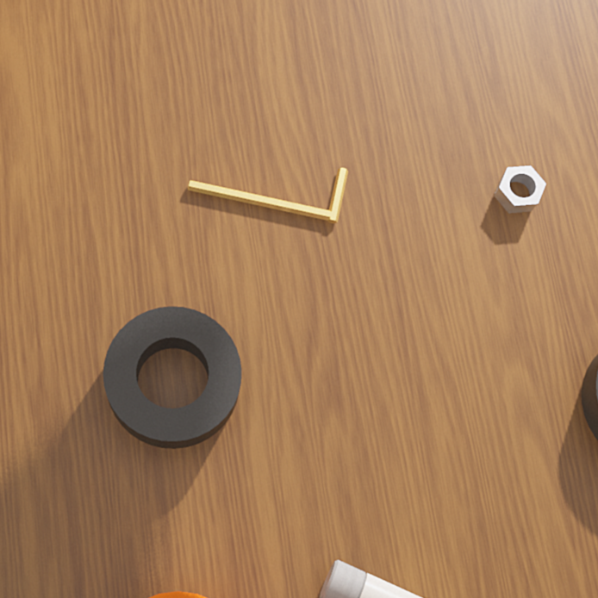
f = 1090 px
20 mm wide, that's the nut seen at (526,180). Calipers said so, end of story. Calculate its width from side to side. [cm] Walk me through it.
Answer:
Physical size = 2.0 cm, as given
So the width is 2.0 cm.
